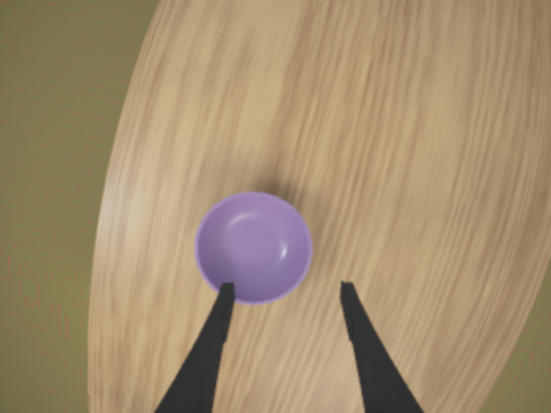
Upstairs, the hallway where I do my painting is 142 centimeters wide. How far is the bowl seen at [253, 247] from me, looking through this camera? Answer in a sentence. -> The camera is separated from the bowl seen at [253, 247] by 30.8 centimeters.
